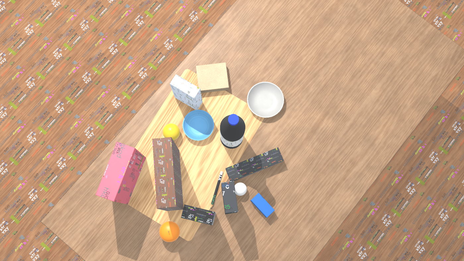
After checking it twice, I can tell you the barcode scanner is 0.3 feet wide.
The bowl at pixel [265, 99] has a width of 0.4 feet.
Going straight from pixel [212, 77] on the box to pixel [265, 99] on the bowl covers 0.6 feet.
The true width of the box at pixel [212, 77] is 0.3 feet.
